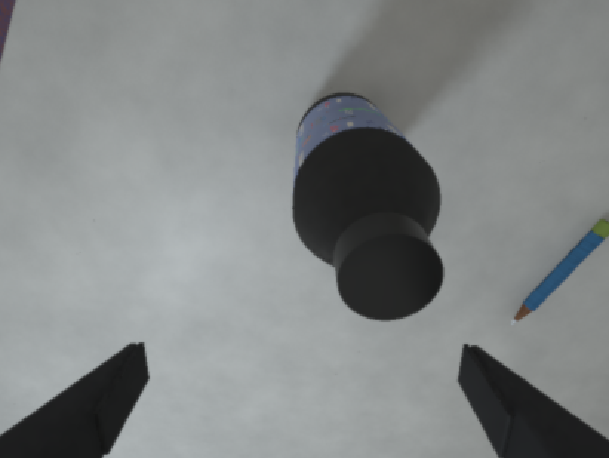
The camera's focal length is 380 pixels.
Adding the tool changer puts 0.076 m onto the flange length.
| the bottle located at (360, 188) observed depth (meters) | 0.122 |
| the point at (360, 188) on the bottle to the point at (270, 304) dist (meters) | 0.201 |
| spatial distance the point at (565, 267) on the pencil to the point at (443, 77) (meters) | 0.168 |
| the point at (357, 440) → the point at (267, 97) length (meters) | 0.344 |
